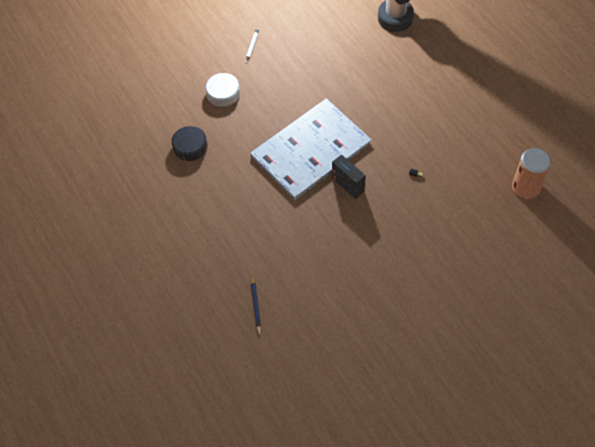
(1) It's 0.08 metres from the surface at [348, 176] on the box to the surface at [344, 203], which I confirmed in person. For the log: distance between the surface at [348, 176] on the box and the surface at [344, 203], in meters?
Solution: 0.08 metres
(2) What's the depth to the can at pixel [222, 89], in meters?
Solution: roughly 2.23 metres
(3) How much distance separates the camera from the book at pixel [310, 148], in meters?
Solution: roughly 2.16 metres
